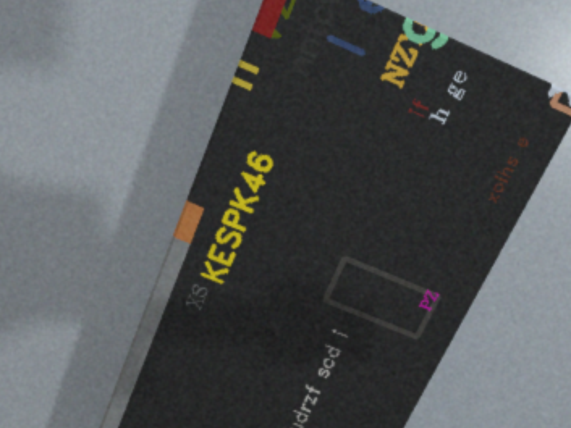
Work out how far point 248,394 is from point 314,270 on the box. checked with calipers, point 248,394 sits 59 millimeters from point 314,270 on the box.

59 millimeters

